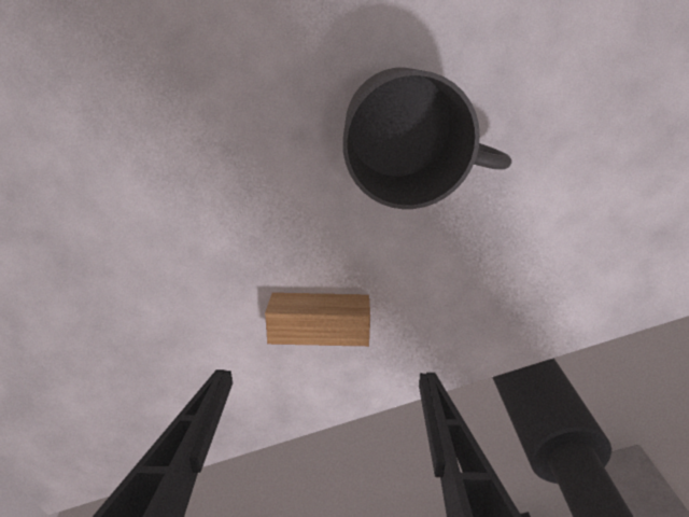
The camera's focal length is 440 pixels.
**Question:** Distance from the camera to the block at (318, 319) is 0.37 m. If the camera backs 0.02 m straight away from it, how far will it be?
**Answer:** 0.39 m

